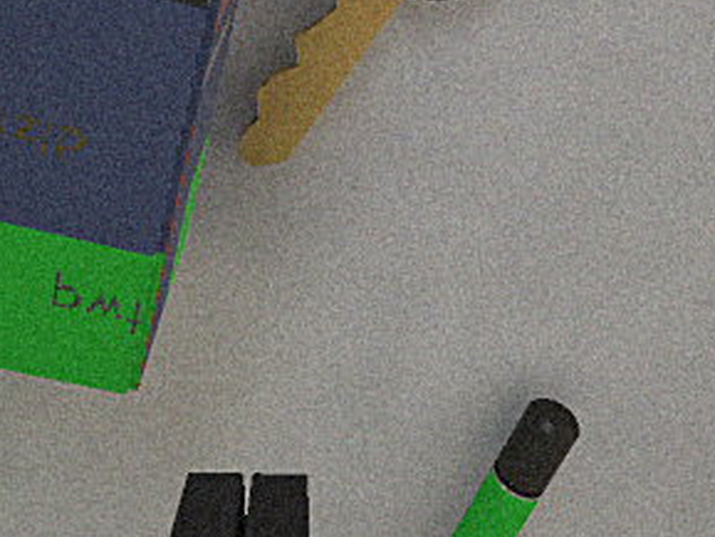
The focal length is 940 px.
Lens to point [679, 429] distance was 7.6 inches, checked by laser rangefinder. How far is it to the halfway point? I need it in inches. 3.8 inches
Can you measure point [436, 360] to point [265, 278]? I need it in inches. 1.5 inches
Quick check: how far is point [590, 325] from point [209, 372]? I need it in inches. 2.9 inches
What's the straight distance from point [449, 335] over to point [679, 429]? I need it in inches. 2.1 inches
